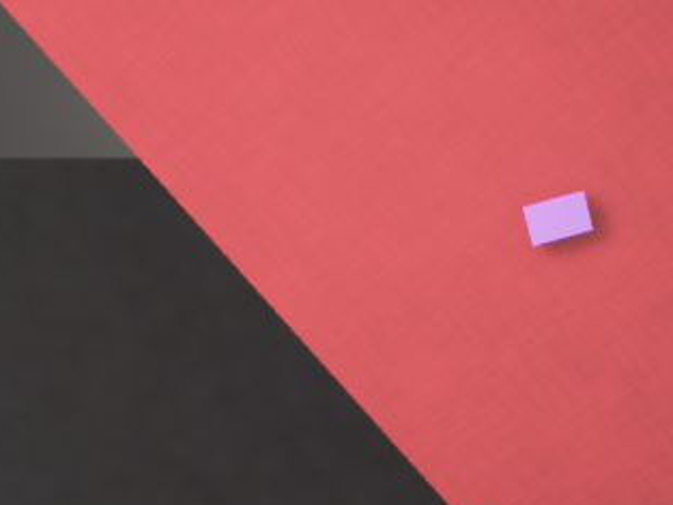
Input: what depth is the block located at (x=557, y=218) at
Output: The depth is 316 millimetres.
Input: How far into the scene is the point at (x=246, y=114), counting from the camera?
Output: The point at (x=246, y=114) sits about 365 millimetres away.
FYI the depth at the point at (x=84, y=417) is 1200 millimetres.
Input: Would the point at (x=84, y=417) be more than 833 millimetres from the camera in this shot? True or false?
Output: true
